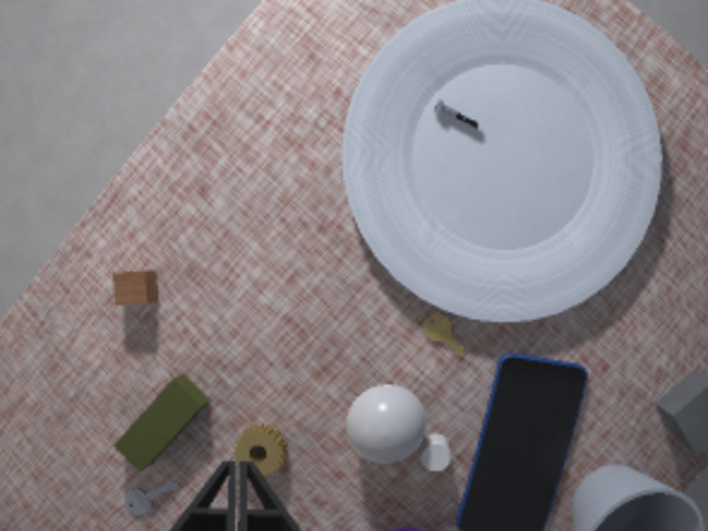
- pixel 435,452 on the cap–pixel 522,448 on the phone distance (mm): 66
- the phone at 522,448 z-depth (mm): 452
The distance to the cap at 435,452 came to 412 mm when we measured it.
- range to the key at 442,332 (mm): 431
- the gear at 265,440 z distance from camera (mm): 431
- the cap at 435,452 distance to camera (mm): 412
